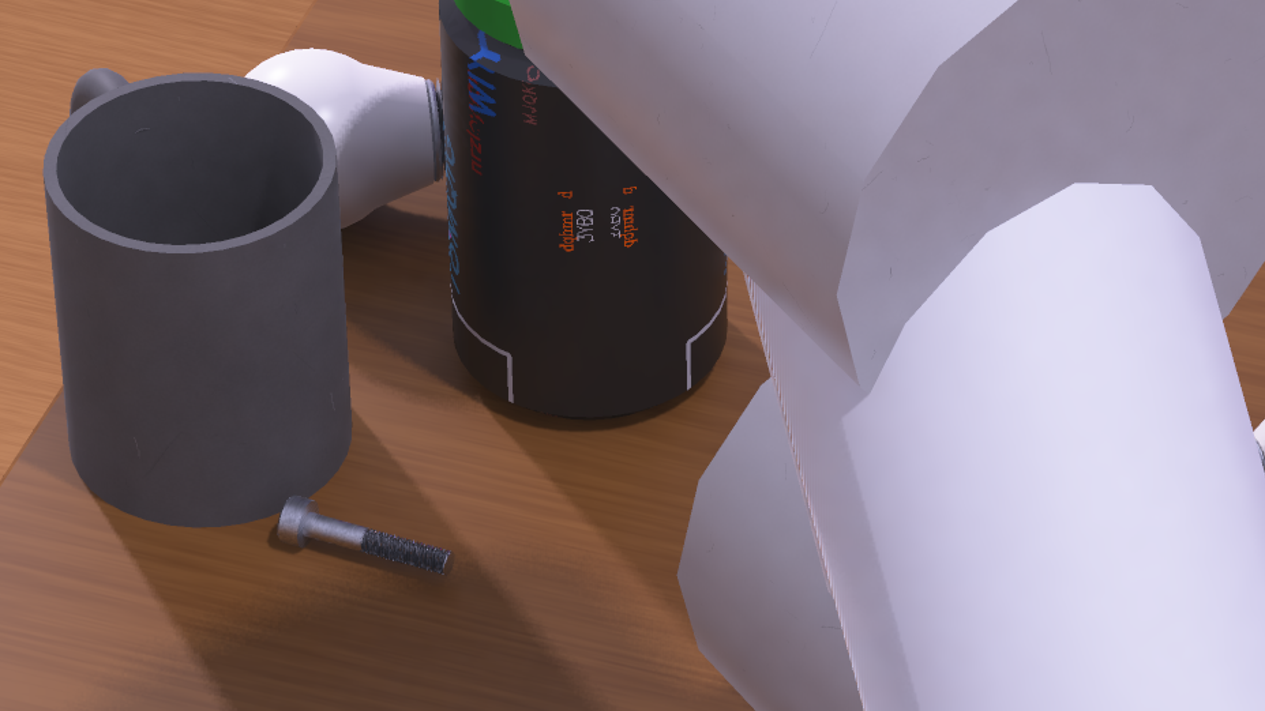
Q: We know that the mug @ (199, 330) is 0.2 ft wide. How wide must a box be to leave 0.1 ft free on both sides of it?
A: 0.4 ft.
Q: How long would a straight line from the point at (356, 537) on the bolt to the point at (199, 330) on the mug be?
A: 0.2 ft.
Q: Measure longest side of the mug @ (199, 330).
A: 0.3 ft.
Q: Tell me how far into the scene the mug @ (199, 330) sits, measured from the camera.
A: 4.5 ft.
